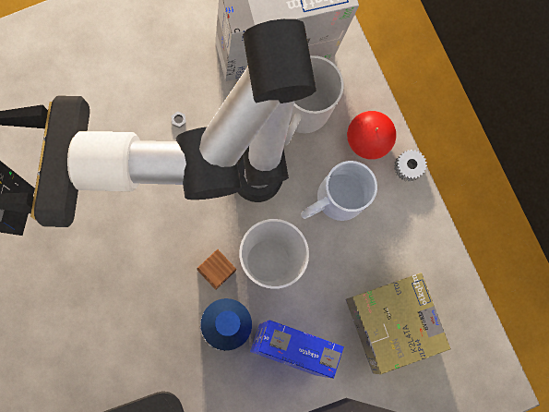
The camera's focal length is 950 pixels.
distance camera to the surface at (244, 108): 78.8 centimetres.
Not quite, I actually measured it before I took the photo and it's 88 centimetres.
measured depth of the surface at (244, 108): 88 centimetres.
